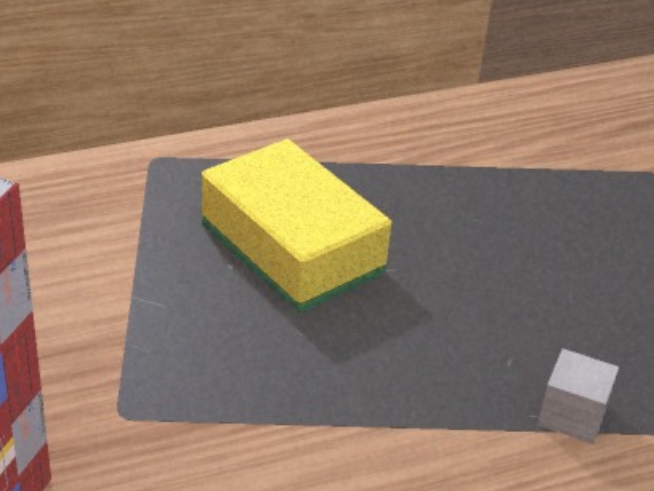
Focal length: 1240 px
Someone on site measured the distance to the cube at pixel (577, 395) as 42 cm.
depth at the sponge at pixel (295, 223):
47 cm
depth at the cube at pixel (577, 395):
42 cm
